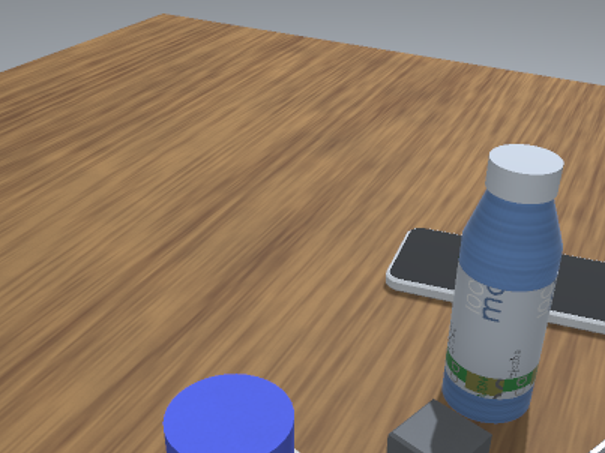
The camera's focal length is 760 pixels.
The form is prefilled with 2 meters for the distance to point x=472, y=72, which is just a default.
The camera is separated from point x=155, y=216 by 0.521 meters.
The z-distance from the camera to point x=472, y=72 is 0.801 meters.
